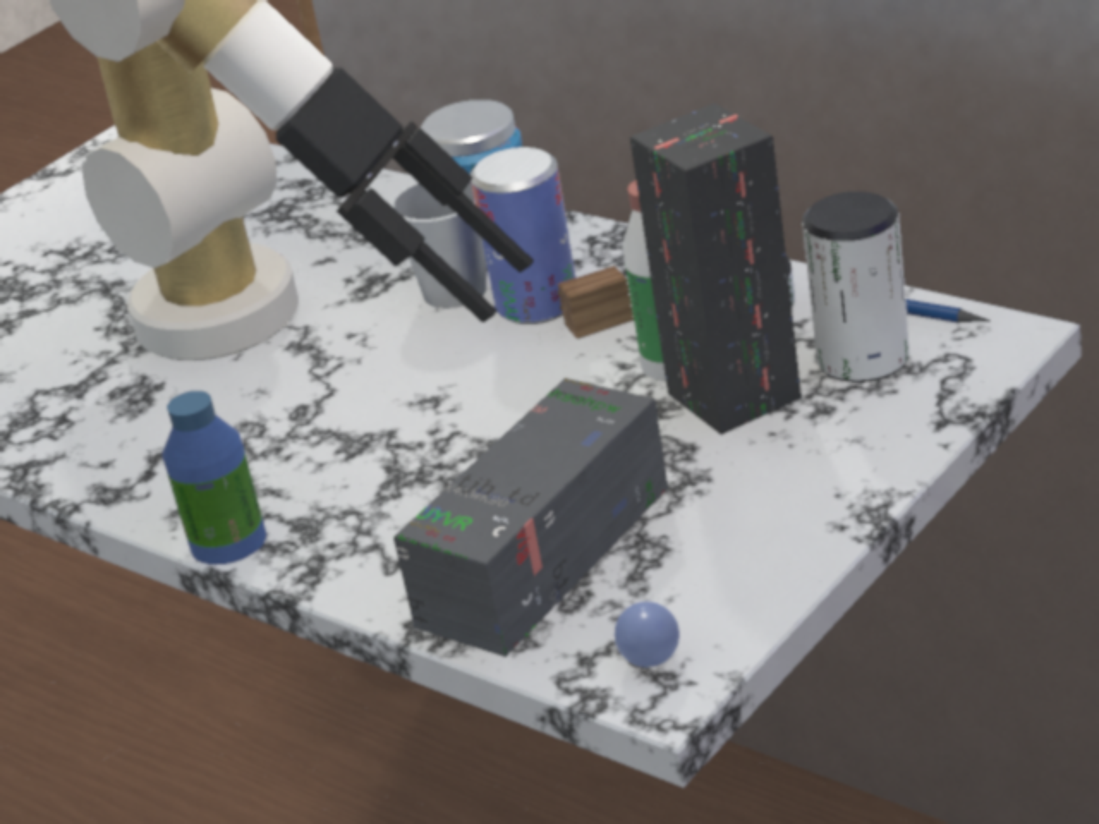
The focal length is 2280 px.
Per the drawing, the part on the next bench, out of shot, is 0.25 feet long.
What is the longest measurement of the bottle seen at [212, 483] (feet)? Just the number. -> 0.4
